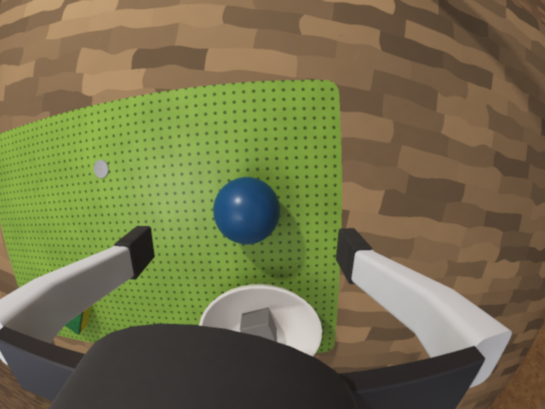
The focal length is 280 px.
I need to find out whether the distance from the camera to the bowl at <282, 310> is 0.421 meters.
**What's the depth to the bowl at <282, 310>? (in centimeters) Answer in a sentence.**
Along the camera's viewing axis, the bowl at <282, 310> is 34.6 centimetres out.

